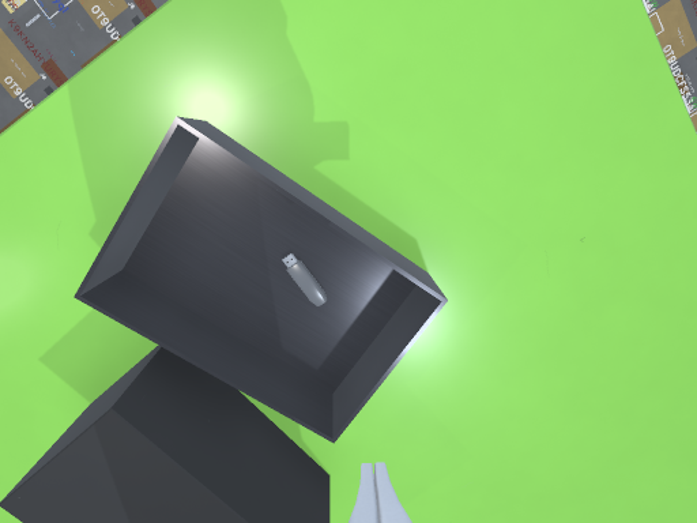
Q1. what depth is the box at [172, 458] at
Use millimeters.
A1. Depth: 224 millimetres.

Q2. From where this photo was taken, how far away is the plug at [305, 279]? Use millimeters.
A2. 285 millimetres, roughly.

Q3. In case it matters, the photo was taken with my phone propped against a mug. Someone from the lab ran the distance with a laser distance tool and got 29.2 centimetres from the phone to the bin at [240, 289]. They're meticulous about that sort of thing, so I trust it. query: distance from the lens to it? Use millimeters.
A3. 292 millimetres from the camera.

